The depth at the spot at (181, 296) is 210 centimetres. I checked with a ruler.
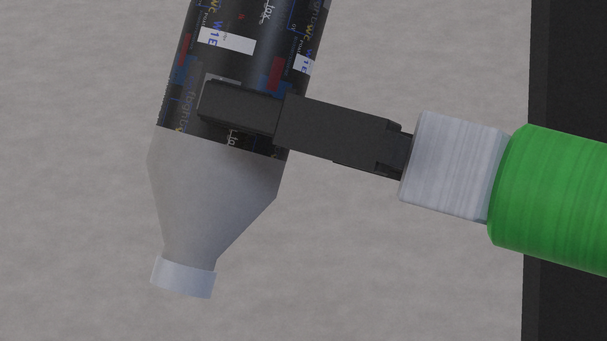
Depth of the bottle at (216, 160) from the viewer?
roughly 51.4 centimetres
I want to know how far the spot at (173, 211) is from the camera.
roughly 52.4 centimetres
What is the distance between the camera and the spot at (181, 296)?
210 centimetres
